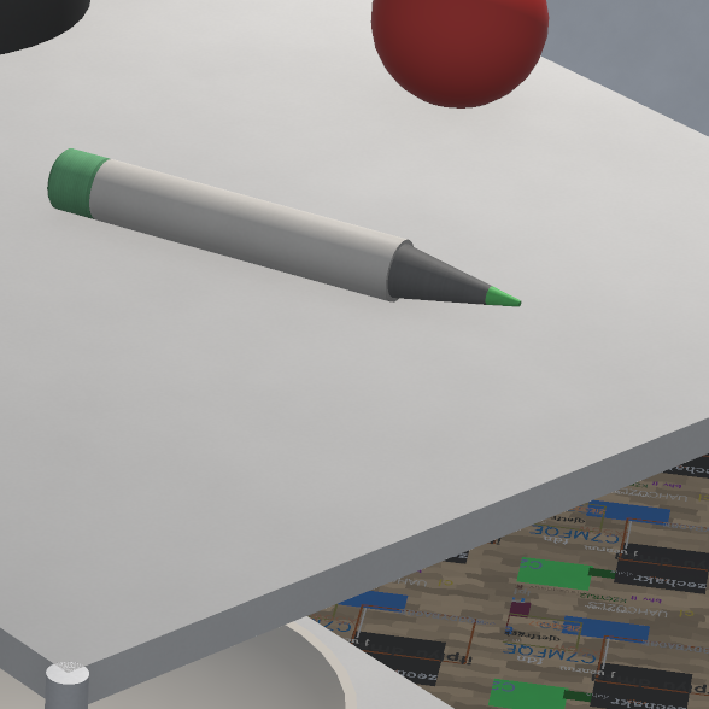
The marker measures 1.4 cm across.
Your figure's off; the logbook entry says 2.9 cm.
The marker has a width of 2.9 cm.
